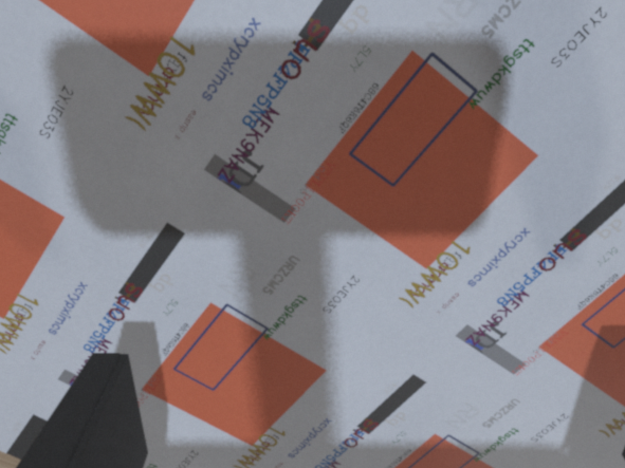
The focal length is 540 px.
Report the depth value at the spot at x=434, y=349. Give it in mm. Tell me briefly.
Its depth is about 96 millimeters.
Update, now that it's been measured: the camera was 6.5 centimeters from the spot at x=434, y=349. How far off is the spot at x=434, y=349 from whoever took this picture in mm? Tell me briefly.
65 millimeters.
